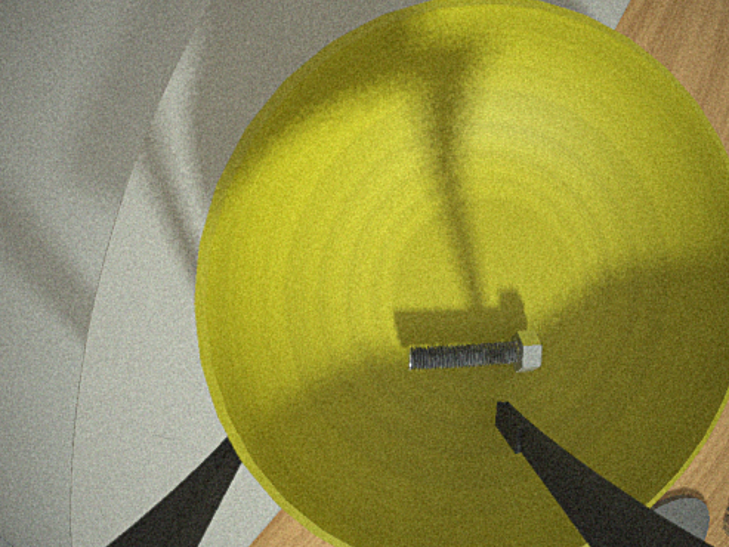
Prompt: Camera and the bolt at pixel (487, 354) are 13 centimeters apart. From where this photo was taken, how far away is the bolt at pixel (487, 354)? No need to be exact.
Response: The depth is 13 centimeters.

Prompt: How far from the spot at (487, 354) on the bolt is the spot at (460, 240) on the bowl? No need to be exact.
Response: I get 4 centimeters.

